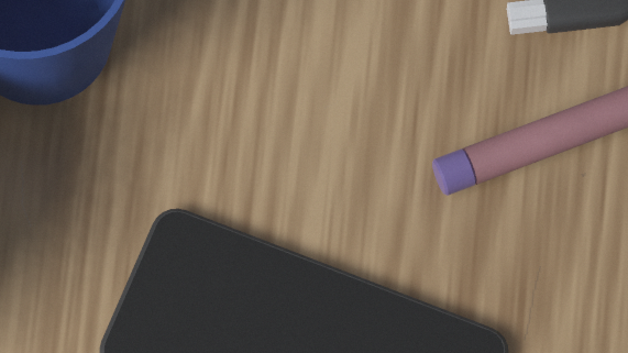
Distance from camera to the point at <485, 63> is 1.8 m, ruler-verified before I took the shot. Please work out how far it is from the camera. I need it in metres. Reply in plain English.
1.8 m from the camera.

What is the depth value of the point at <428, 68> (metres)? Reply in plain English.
Depth: 1.8 m.

